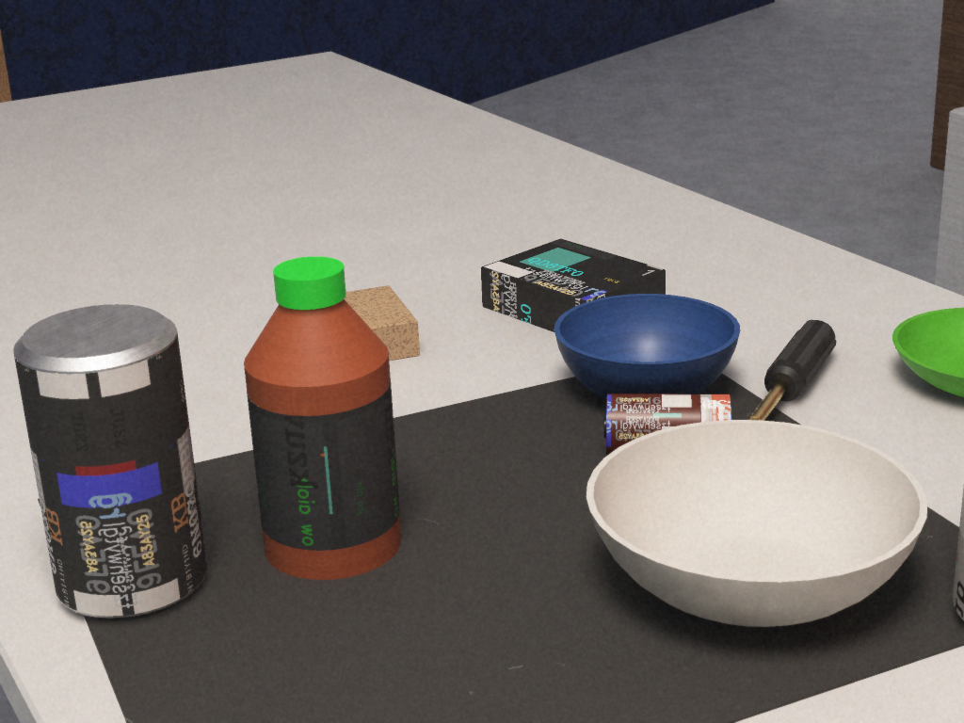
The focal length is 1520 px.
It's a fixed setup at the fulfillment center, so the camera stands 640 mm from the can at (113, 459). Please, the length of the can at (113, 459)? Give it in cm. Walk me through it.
Distance from the camera = 64.0 cm (given)
Endpoints: (89, 306), (141, 617)
Apparent size = √((141 − 89)² + (617 − 306)²) = 315 px
Physical size = distance from the camera × apparent size / focal length = 64.0 × 315 / 1520 = 13.3 cm
